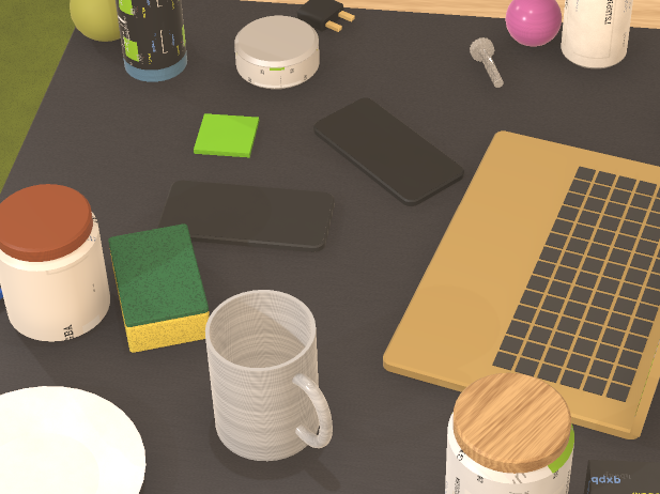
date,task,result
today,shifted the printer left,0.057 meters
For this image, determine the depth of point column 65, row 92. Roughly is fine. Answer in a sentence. Seen from the camera, point column 65, row 92 lies at a depth of 1.6 meters.
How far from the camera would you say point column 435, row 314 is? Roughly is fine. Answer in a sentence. The camera sees point column 435, row 314 at a depth of 1.4 meters.
